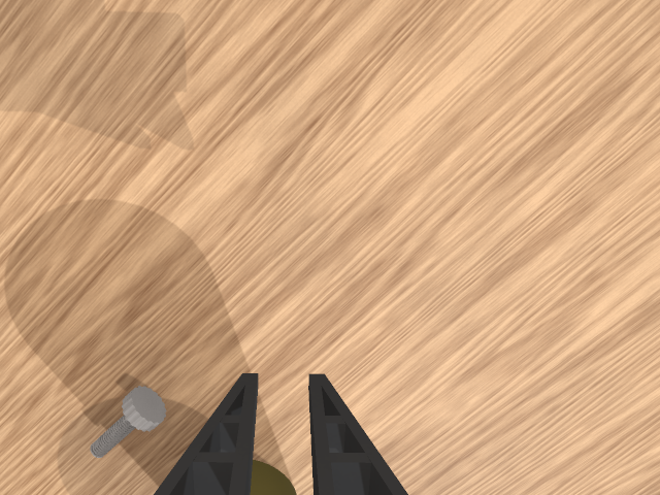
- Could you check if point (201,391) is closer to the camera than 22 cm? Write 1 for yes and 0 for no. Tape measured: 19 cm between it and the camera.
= 1
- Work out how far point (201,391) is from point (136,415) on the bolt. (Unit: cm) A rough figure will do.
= 2
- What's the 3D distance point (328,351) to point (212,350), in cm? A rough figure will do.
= 4
